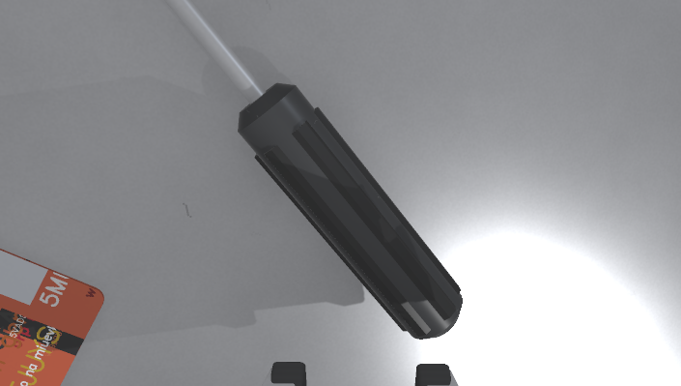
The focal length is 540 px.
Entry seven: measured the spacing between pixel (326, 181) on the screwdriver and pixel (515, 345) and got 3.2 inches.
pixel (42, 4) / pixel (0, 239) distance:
2.2 inches
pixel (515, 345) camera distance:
6.2 inches
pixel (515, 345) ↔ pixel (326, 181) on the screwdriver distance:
3.2 inches
